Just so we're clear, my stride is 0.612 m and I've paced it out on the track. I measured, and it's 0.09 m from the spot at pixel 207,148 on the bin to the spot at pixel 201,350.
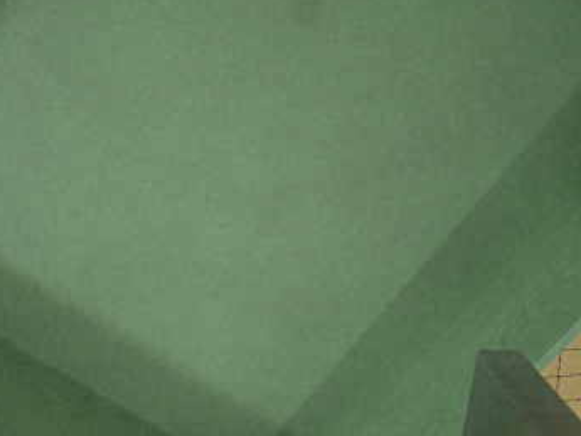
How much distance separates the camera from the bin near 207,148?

The camera sees the bin near 207,148 at a depth of 0.228 m.

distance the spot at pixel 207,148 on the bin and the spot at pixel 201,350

Measured point to point, the spot at pixel 207,148 on the bin and the spot at pixel 201,350 are 0.09 m apart.

